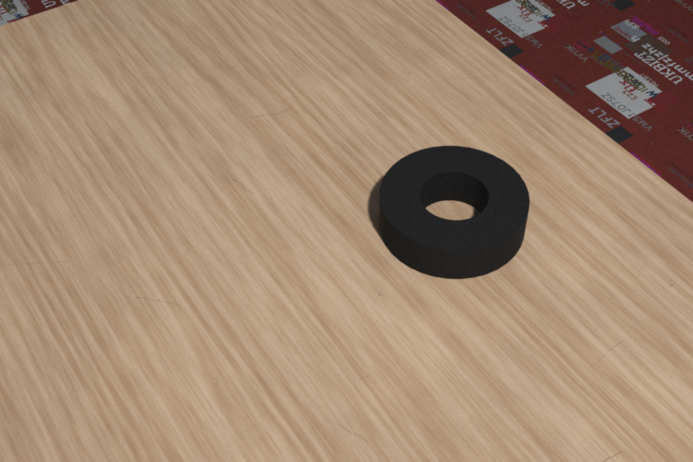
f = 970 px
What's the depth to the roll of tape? The roll of tape is at a depth of 0.429 metres.
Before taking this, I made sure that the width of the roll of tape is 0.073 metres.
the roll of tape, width The roll of tape measures 0.073 metres across.
